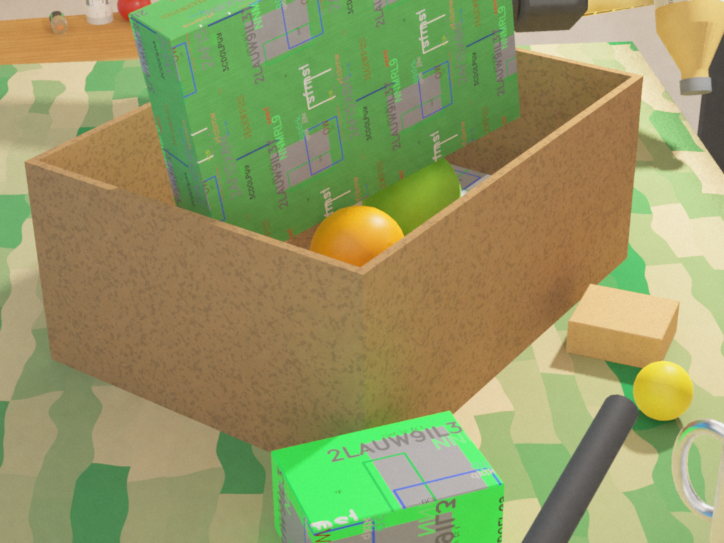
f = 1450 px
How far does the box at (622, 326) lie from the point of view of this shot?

1110 mm

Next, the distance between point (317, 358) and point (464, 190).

322 mm

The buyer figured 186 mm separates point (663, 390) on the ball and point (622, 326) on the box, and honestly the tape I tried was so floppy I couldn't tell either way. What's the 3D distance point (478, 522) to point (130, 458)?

266 mm

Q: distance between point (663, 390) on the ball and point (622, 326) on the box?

95 mm

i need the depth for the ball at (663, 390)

1026 mm

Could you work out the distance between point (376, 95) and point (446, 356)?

195 mm

